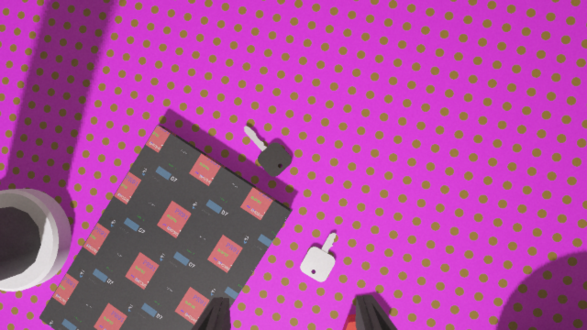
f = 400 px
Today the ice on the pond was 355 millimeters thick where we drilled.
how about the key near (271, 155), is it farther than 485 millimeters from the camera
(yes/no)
No

